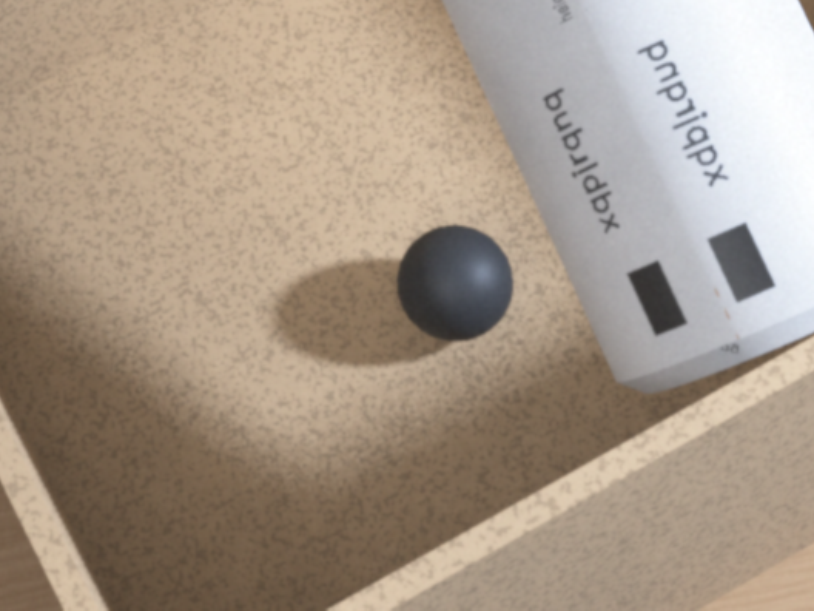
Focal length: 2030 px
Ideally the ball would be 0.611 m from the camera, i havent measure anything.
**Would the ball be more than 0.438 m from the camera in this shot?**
yes

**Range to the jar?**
0.514 m

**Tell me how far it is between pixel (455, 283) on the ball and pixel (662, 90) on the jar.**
0.175 m

